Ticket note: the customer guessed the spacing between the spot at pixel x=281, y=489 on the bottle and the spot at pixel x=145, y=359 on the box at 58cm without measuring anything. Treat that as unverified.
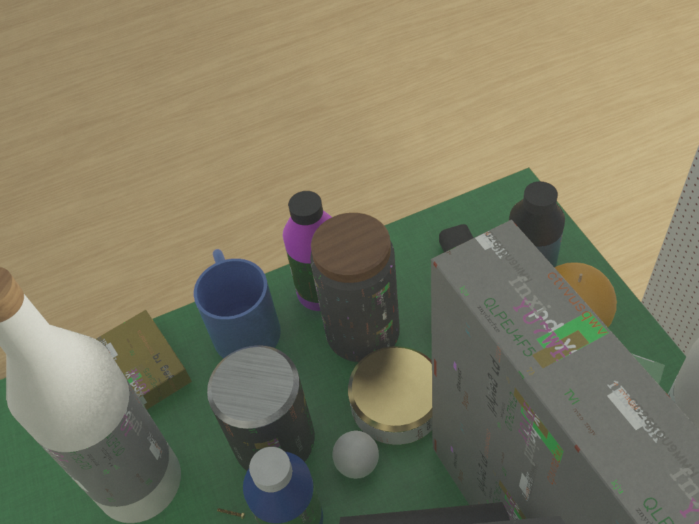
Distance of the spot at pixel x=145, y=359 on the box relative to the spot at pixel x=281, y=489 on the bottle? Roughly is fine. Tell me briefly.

Straight line: 23cm.

